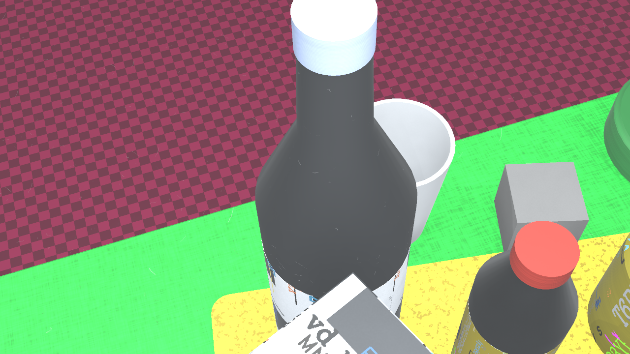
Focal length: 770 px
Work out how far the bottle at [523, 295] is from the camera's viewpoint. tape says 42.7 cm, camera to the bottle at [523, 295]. 42.7 cm.
